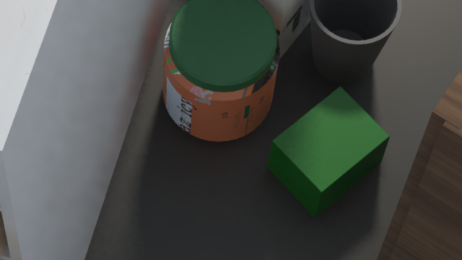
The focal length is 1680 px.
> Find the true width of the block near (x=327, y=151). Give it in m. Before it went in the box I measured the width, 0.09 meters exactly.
According to the information above, 0.09 meters.
